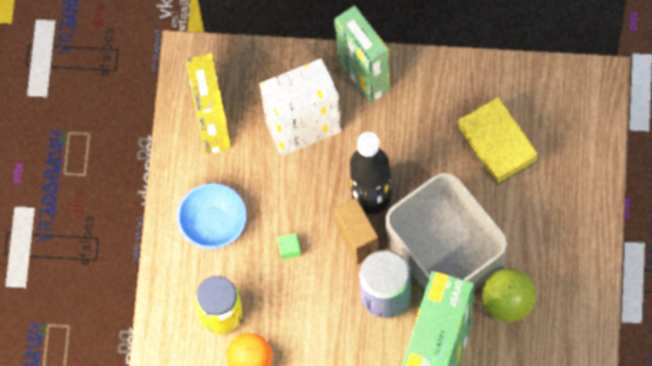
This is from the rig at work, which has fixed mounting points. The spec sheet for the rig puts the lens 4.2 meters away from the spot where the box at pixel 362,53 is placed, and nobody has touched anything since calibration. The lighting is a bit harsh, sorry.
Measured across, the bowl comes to 0.1 meters.
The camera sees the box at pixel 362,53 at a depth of 4.2 meters.
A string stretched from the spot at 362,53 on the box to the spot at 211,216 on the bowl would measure 0.35 meters.
